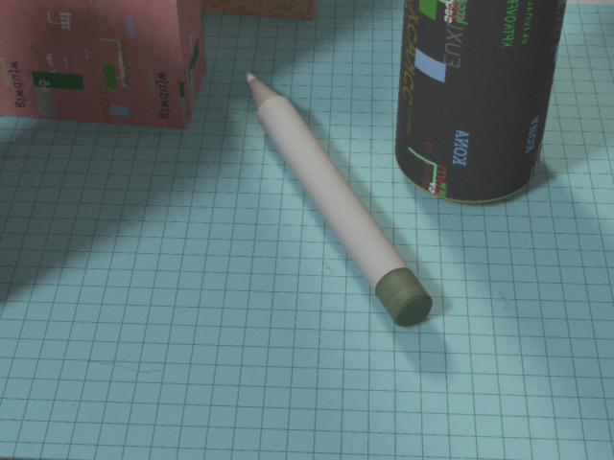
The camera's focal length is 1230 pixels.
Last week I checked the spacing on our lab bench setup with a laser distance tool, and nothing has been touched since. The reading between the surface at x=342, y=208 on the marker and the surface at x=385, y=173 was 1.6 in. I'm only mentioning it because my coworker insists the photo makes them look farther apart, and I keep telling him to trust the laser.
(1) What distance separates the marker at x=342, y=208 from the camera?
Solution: about 16.9 in
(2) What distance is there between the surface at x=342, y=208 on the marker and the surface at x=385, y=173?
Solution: 1.6 in
